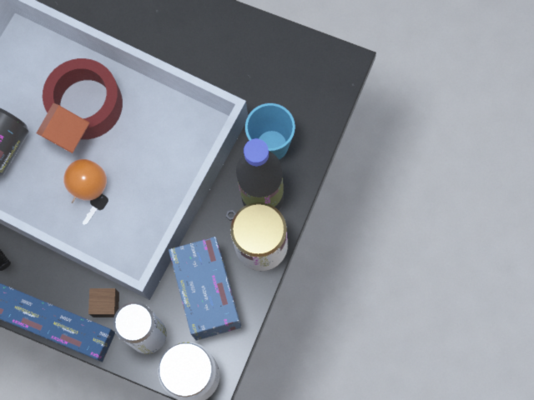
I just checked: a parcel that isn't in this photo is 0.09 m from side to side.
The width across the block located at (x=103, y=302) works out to 0.04 m.
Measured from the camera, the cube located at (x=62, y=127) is 1.47 m away.
